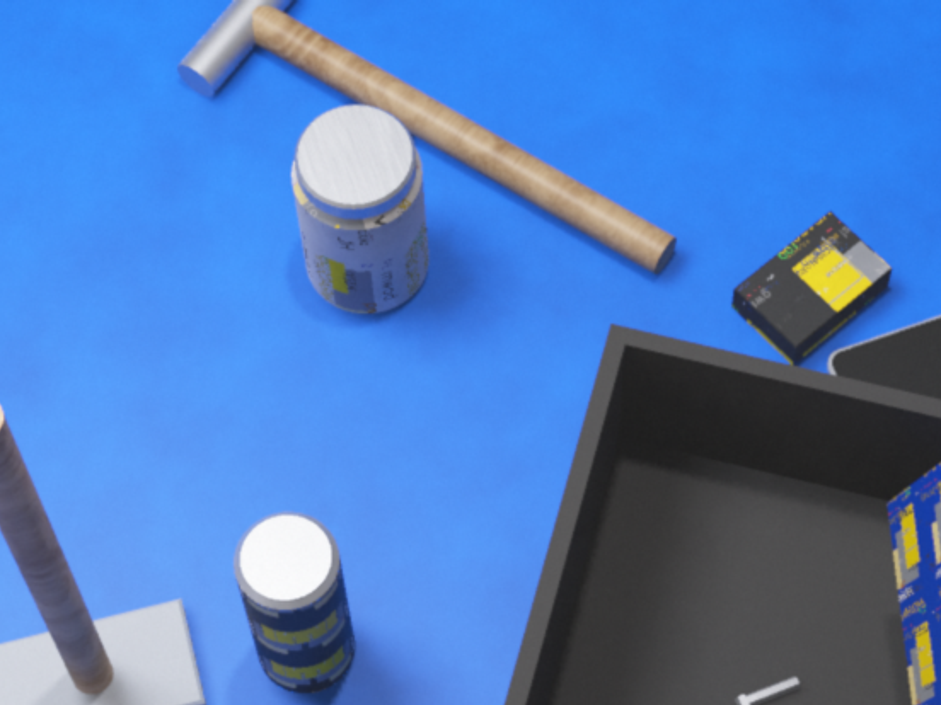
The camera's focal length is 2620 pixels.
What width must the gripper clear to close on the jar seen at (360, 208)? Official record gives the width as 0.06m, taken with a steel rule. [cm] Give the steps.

Real size ~ 6.0 cm (your figure)
Answer: 6.0 cm
